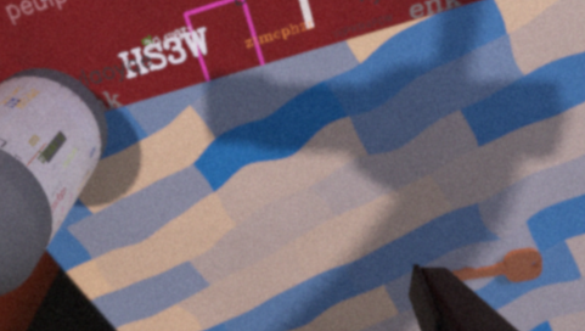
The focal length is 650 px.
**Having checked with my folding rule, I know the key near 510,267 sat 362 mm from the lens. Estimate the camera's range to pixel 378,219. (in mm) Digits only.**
352

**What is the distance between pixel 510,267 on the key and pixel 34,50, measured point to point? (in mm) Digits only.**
274

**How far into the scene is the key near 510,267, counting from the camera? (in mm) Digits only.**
362

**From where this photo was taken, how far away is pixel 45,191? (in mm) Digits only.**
240

